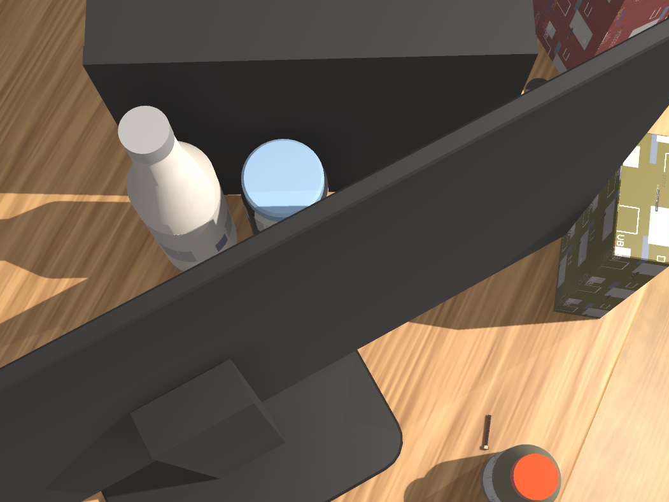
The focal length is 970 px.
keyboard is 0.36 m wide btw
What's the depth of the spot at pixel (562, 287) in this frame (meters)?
0.747 m.
